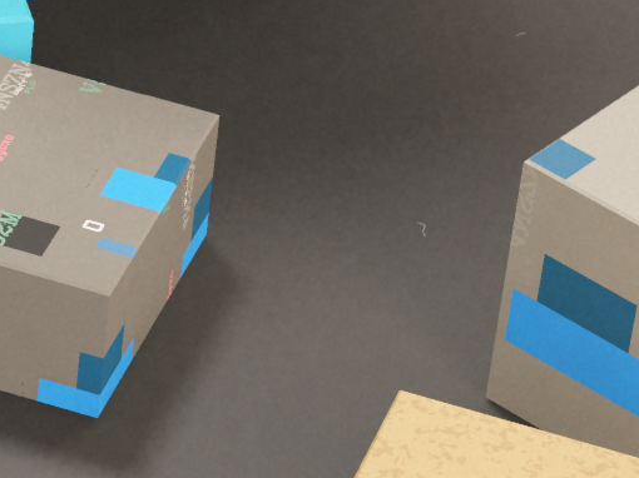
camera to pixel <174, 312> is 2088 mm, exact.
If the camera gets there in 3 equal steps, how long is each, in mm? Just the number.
696
